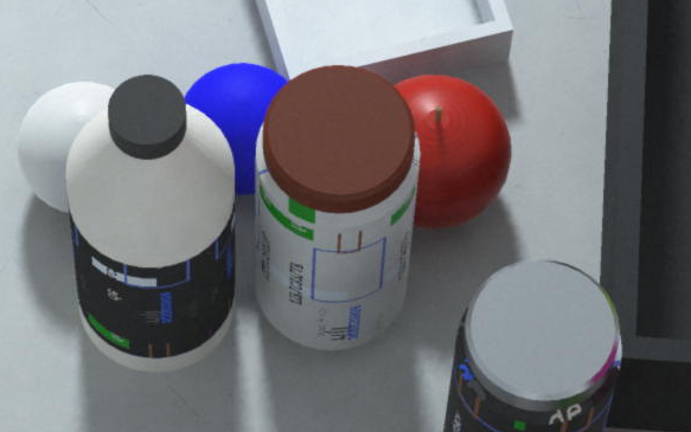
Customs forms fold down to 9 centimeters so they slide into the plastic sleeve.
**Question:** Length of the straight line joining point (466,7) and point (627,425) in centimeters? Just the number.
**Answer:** 21

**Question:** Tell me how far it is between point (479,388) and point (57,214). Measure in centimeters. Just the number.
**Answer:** 24

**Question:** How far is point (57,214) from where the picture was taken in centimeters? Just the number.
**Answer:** 152

